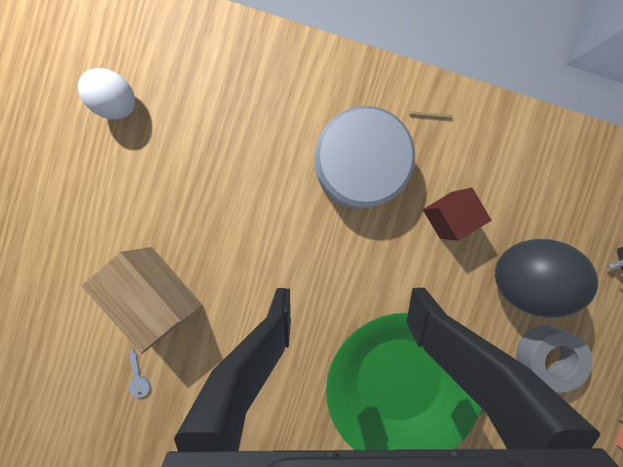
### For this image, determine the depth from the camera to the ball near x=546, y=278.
20.5 cm.

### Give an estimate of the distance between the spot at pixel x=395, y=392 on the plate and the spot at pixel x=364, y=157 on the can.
22.7 cm.

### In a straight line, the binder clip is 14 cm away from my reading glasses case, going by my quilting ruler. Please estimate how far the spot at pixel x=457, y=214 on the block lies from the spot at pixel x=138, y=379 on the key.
33.5 cm.

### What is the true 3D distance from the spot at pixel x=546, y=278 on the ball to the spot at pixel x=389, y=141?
16 cm.

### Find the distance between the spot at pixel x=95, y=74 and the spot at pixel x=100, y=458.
36 cm.

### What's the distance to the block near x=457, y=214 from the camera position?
22.9 cm.

